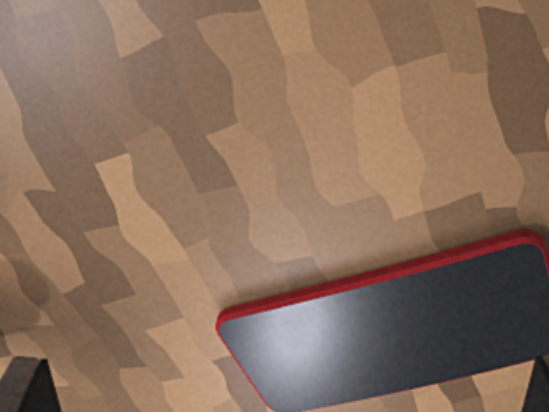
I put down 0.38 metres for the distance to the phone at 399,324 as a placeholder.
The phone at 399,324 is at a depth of 0.282 metres.
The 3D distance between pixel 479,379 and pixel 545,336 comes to 0.045 metres.
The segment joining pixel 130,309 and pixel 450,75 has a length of 0.181 metres.
